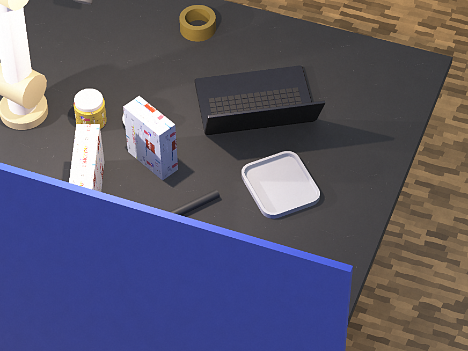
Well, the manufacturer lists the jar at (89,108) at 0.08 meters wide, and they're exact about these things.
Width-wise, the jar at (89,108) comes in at 0.08 meters.
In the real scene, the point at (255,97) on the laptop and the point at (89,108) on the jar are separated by 0.46 meters, point to point.
